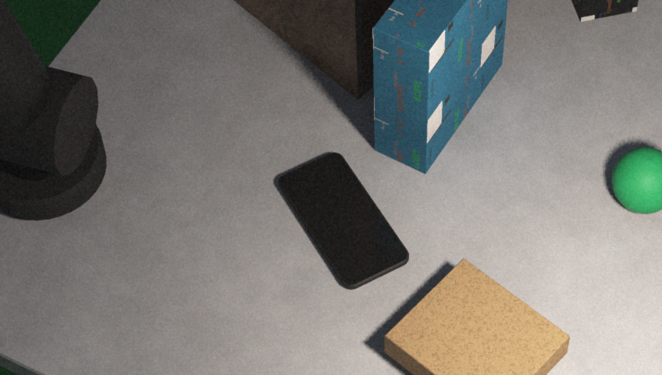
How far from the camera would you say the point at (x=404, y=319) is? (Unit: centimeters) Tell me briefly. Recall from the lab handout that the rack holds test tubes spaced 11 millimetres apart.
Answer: Relative to the camera, the point at (x=404, y=319) sits at a depth of 153 cm.
